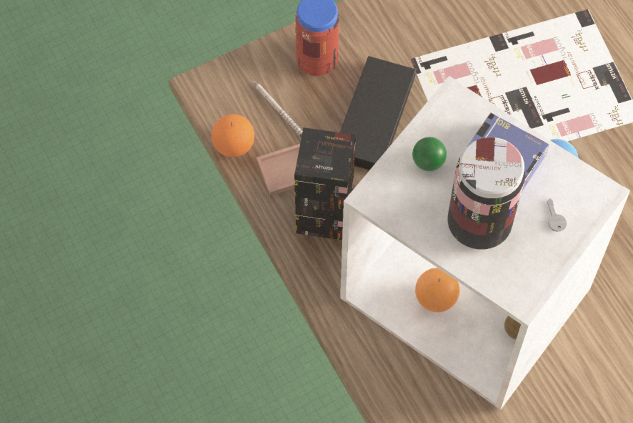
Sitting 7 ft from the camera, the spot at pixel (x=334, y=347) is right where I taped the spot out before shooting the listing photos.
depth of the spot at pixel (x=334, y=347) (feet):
7
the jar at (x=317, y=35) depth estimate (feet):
7.3
